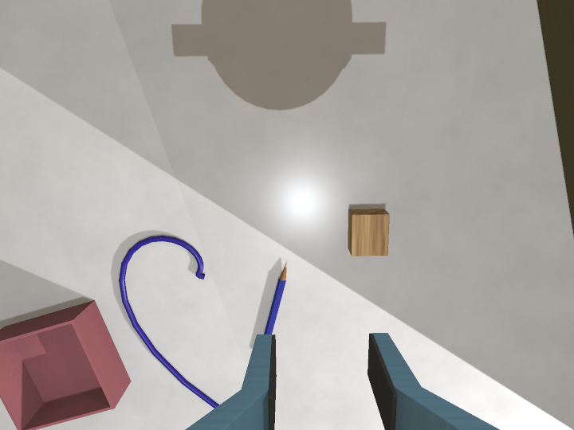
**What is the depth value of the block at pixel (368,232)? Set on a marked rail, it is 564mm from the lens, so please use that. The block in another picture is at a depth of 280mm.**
564mm

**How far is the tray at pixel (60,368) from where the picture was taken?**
656mm

